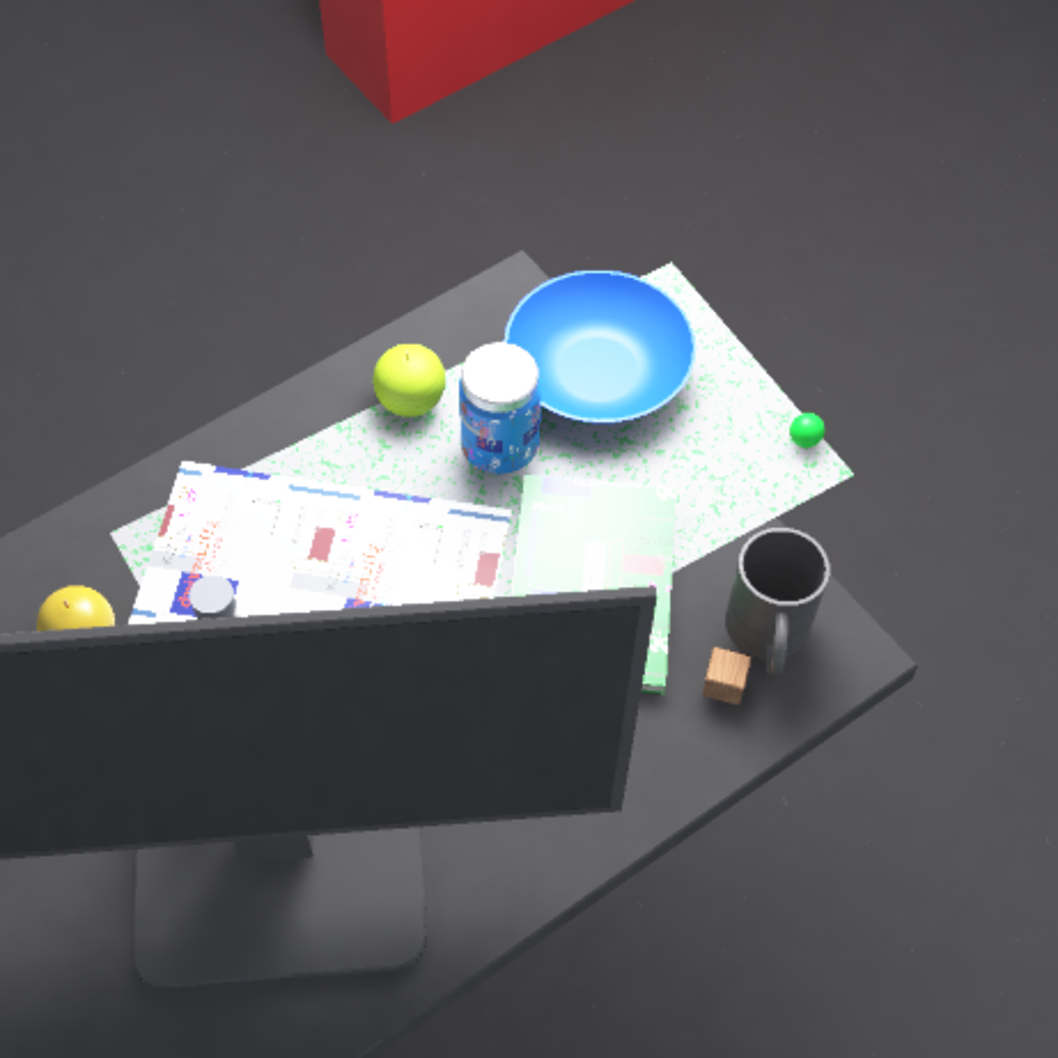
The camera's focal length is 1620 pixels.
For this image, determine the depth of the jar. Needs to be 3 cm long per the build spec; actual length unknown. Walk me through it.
Actual span ≈ 11.5 cm
Edges: (500, 343), (500, 471)
Apparent span = 471 - 343 = 128 px
Distance from the camera = focal length × actual span / apparent span = 1620 × 11.5 / 128 = 145.5 cm
